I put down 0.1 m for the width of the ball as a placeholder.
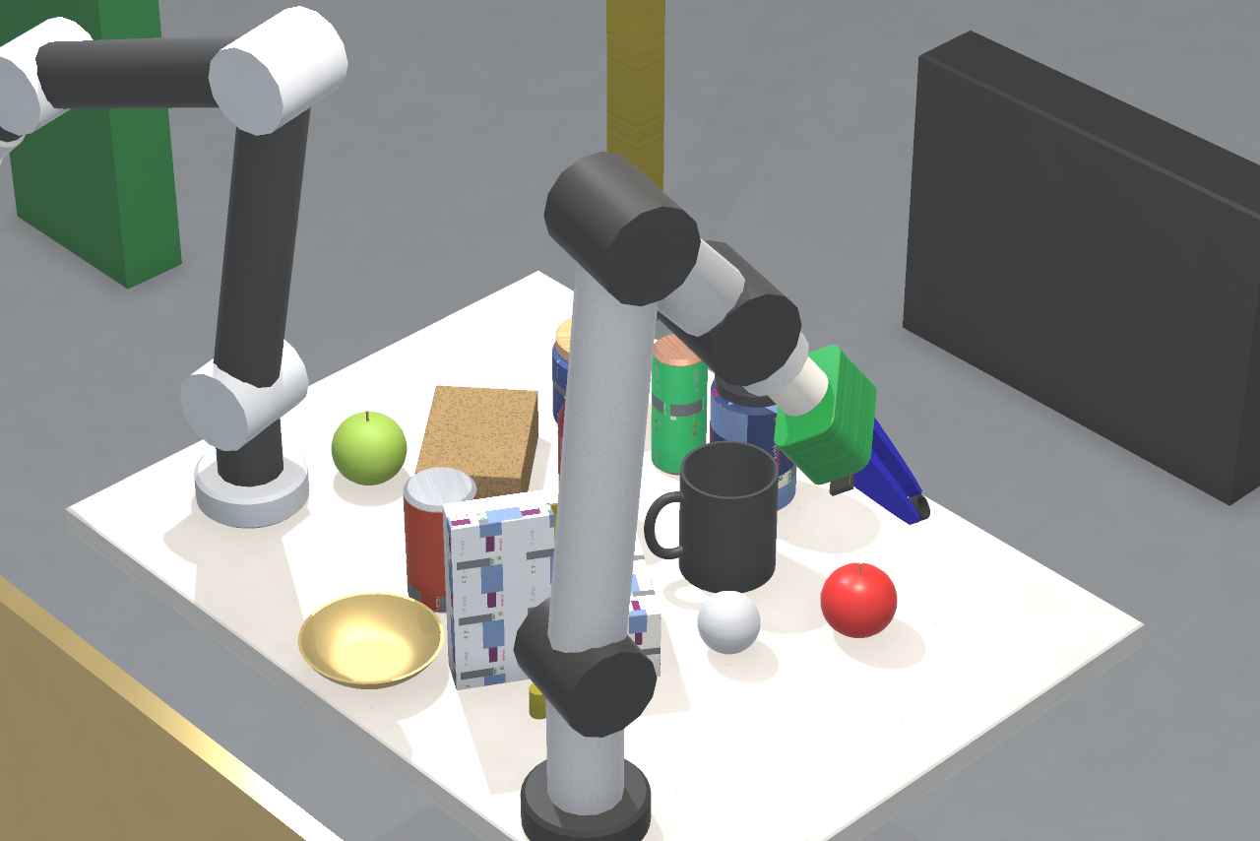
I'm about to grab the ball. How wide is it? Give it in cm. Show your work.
Depth ≈ 293.8 cm
Opposite edges: (702, 640), (754, 605)
Apparent size = √((754 - 702)² + (640 - 605)²) = 63 px
Focal length ≈ 3310 px
Real size = depth × apparent size / focal length = 293.8 × 63 / 3310 = 5.6 cm
